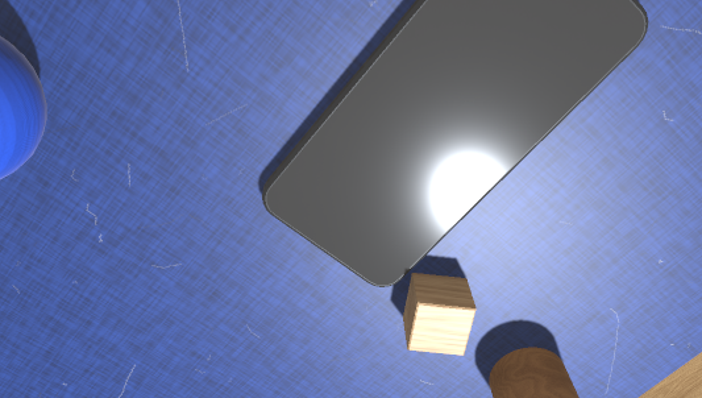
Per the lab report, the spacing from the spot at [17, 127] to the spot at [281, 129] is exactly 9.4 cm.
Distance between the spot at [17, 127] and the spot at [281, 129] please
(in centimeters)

9.4 centimeters

